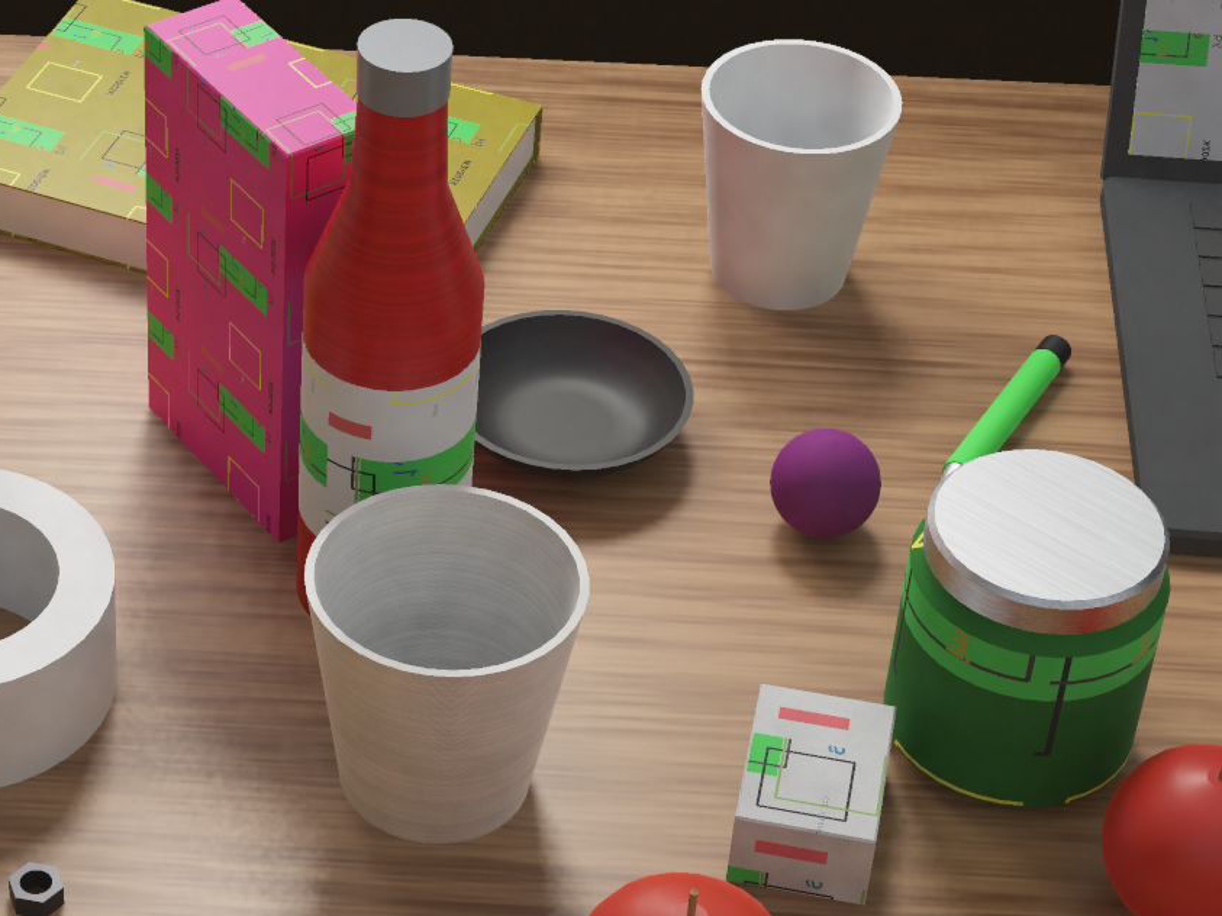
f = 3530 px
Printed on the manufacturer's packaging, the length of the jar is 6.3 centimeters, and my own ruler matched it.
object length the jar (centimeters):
6.3
